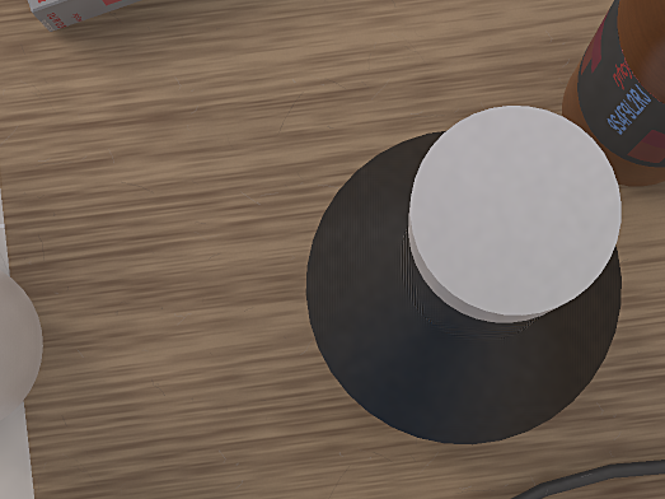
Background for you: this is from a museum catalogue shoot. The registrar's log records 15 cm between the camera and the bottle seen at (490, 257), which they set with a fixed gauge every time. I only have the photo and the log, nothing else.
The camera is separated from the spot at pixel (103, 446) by 42 cm.
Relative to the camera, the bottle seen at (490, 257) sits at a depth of 15 cm.
